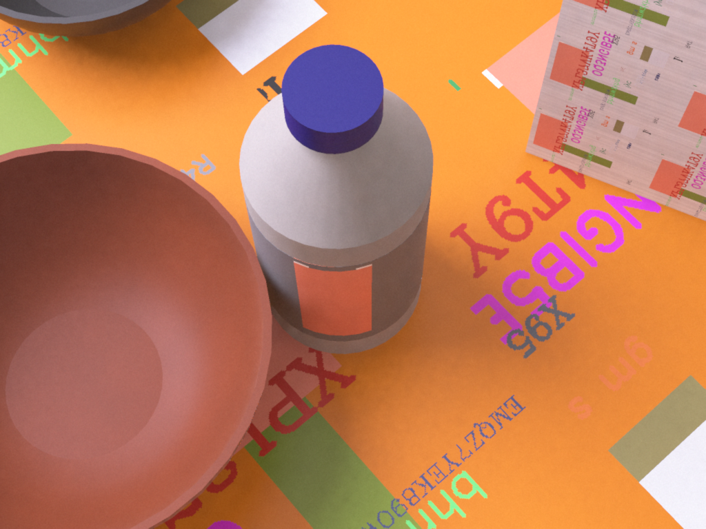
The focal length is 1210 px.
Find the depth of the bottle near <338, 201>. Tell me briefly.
0.374 m or so.
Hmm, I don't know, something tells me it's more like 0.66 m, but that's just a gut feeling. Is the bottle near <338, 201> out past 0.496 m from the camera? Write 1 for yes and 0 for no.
0
